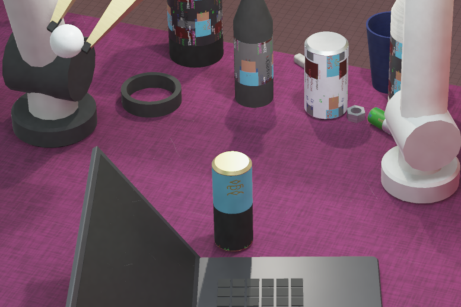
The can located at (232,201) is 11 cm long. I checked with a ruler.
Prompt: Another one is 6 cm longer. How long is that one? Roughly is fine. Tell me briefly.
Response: It works out to 17 cm.

